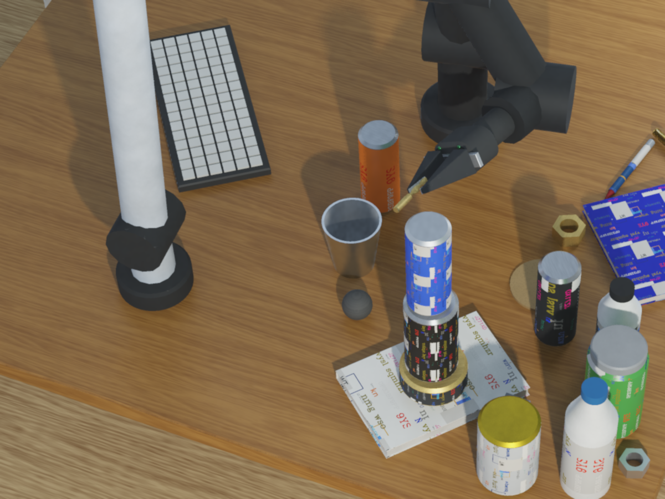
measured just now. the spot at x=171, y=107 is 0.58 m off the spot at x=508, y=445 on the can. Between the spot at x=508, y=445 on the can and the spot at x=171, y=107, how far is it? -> 0.58 m
